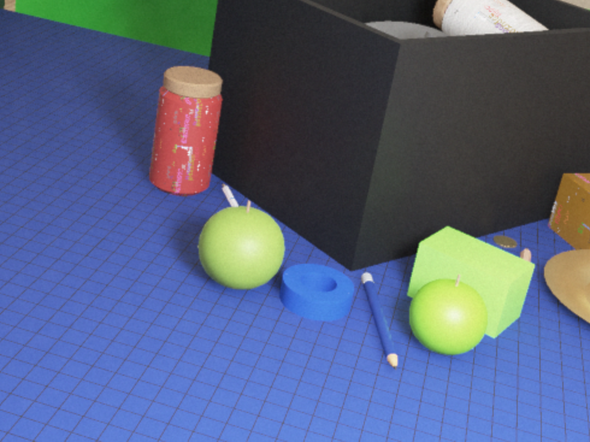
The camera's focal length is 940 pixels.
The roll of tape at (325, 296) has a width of 5.8 cm.
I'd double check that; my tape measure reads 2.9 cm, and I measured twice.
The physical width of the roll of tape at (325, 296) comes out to 2.9 cm.
